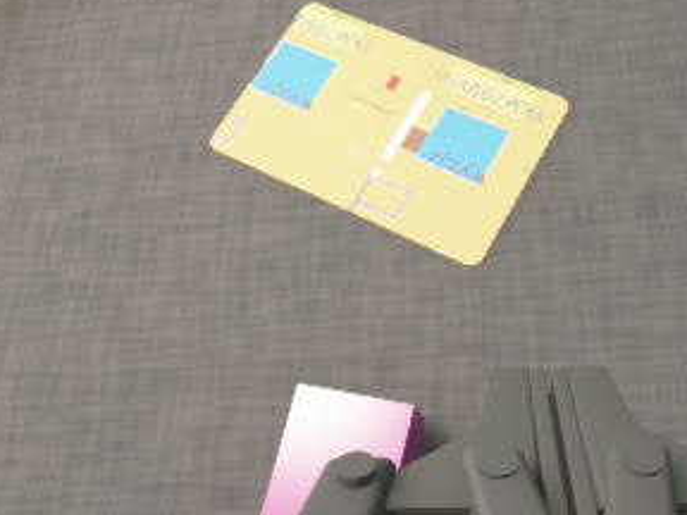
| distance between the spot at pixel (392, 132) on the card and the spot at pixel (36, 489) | 12.7 cm. |
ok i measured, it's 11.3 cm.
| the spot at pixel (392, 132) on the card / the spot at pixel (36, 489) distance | 11.3 cm. |
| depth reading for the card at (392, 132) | 18.4 cm. |
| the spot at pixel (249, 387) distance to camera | 16.8 cm. |
